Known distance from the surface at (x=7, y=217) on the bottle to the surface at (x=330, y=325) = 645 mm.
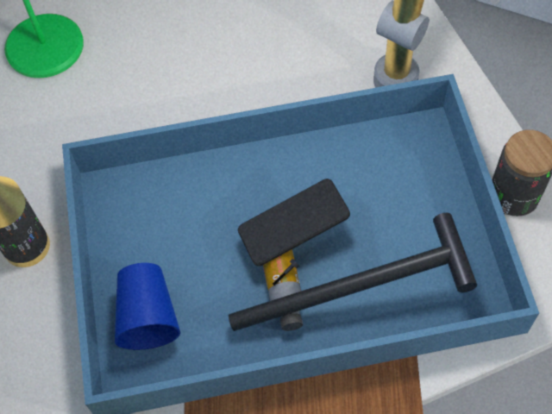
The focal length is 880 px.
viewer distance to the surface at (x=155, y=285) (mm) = 1670
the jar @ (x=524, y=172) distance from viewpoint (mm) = 1673
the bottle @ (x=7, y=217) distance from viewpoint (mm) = 1642
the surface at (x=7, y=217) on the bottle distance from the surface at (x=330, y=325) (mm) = 645
